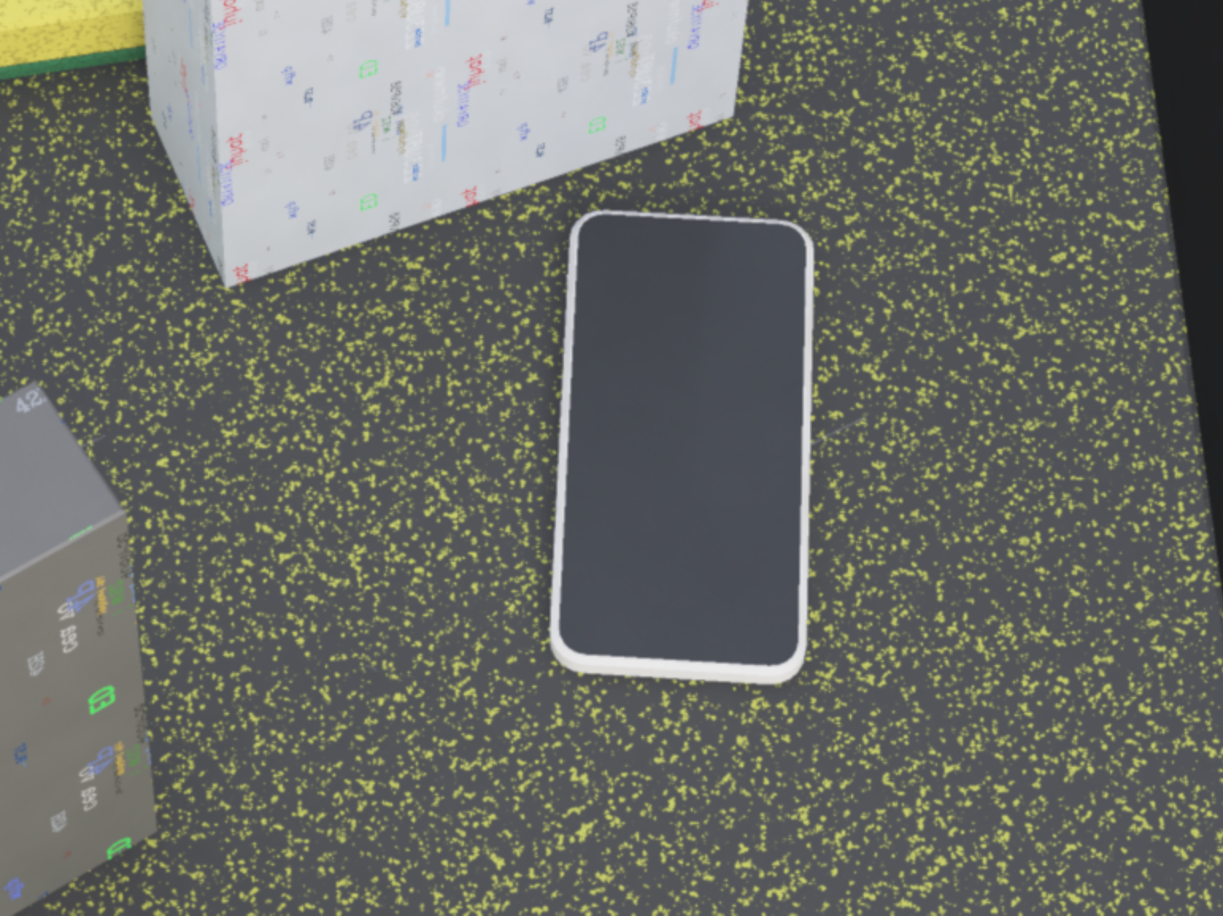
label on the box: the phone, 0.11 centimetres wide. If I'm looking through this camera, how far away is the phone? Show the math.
0.11 centimetres can't be right, so I'll go by the picture.
True span ≈ 6.8 cm
Edge pixels: (561, 440), (808, 453)
Span in the image = sqrt((808 - 561)^2 + (453 - 440)^2) = 247 px
Focal length ≈ 4660 px
Distance from the camera = focal length * true span / span in the image = 4660 * 6.8 / 247 = 128.3 cm
